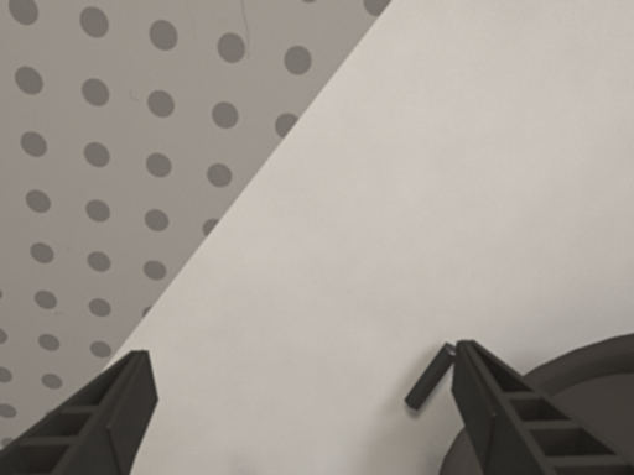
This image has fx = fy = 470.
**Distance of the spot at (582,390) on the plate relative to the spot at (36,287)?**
approx. 222 mm

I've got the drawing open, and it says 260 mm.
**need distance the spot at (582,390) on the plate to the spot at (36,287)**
260 mm

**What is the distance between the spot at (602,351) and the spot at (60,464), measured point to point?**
approx. 202 mm

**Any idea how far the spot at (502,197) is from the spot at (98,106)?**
approx. 162 mm

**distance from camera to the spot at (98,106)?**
approx. 178 mm

